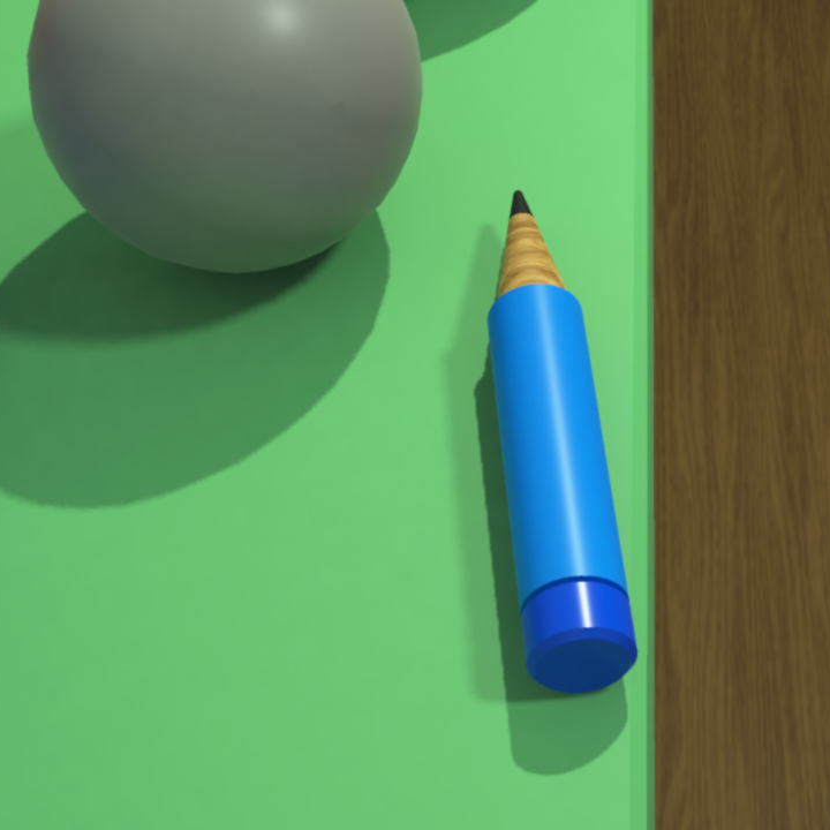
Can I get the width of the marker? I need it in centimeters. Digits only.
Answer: 1.4
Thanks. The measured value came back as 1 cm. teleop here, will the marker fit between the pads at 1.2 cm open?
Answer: yes
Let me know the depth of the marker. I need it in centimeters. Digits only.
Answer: 17.4
